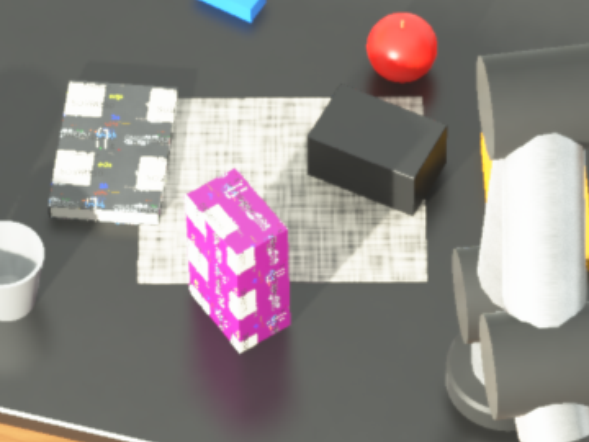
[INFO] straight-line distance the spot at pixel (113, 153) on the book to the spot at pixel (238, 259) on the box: 1.1 ft
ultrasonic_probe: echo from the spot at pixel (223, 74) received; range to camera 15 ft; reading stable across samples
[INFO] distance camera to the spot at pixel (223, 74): 15 ft
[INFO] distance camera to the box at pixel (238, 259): 13.8 ft
